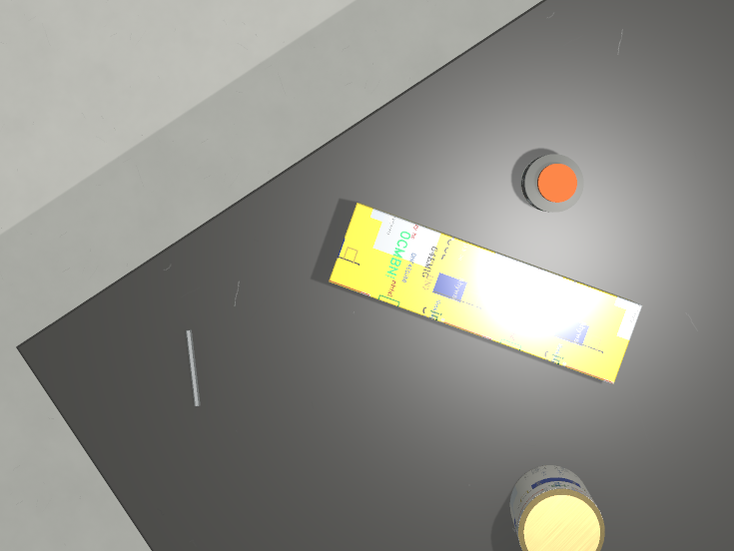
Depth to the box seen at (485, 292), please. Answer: Around 136cm.
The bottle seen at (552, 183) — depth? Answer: Around 132cm.
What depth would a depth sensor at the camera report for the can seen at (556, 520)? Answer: Around 131cm.
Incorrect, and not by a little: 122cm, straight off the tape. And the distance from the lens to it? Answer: 122cm.
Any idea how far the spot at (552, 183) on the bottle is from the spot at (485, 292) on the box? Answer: Around 10cm.
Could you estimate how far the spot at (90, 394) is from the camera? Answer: Around 134cm.
